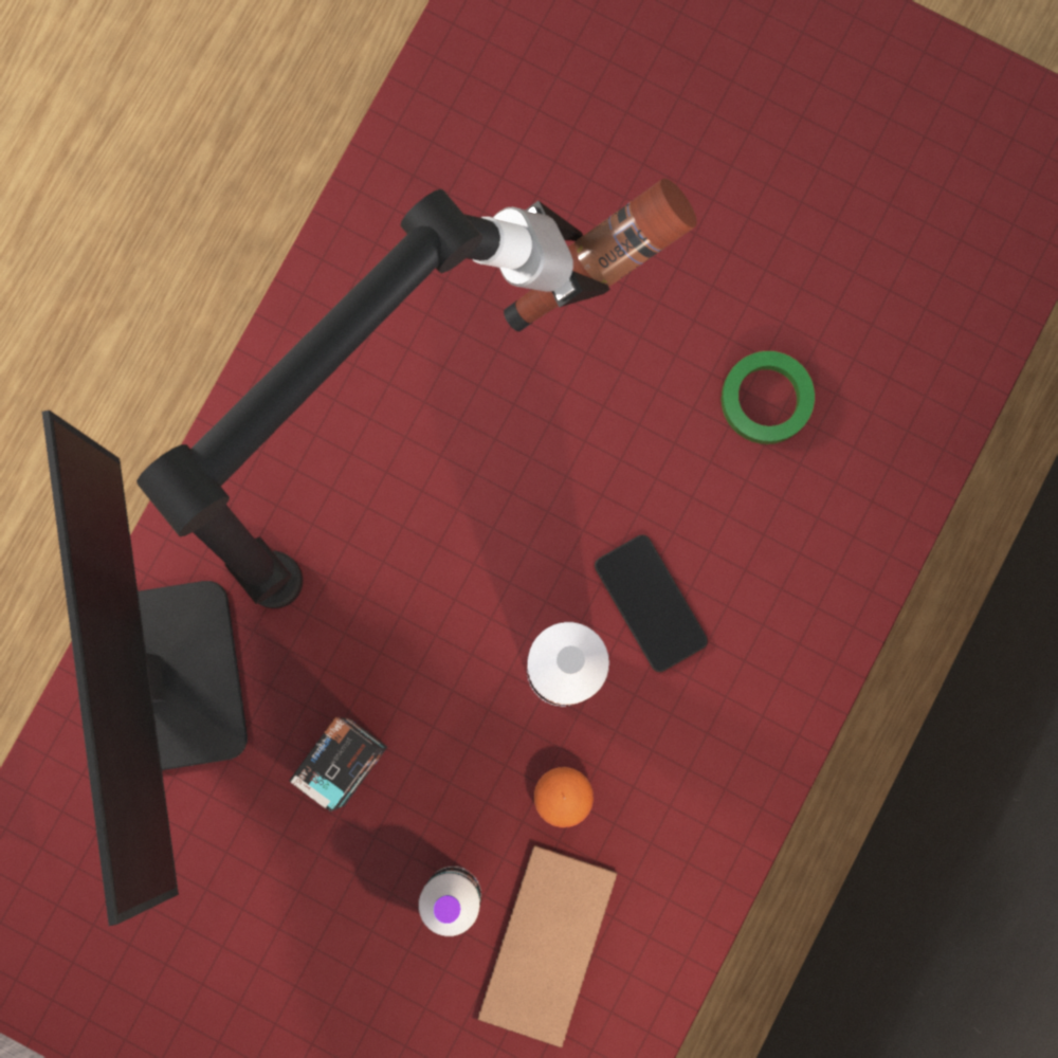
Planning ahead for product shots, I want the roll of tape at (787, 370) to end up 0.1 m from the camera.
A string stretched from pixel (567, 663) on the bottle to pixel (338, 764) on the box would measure 0.31 m.
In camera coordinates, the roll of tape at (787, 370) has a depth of 2.18 m.
